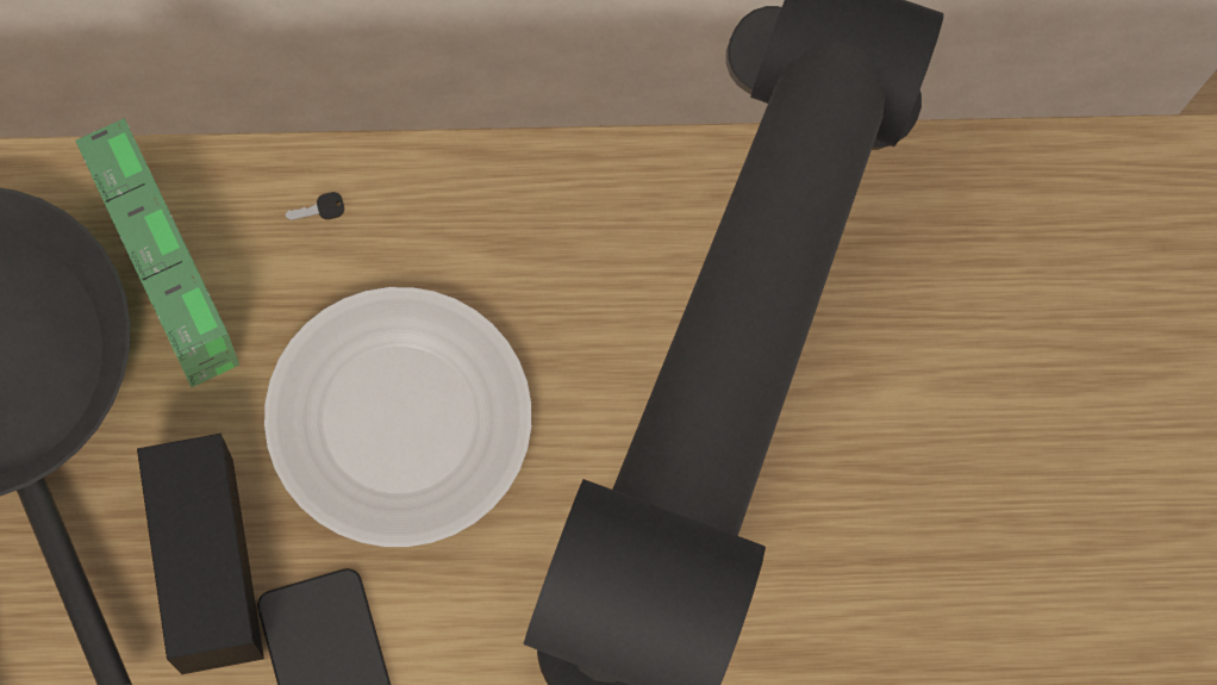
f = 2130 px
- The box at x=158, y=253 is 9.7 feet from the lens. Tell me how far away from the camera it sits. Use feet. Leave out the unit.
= 9.7
